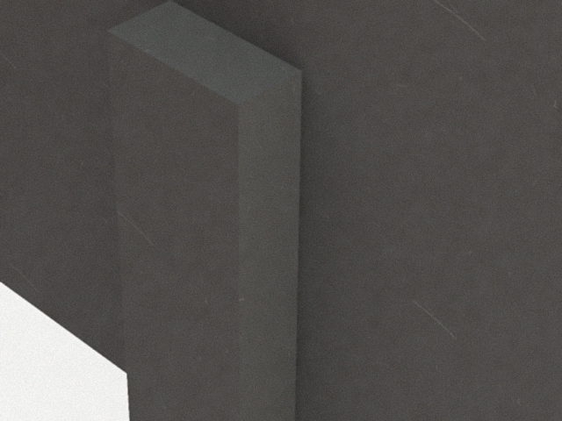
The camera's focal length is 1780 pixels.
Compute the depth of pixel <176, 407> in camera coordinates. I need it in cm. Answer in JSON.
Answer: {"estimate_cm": 58.4}
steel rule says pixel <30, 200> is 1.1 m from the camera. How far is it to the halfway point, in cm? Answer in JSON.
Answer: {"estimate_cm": 55}
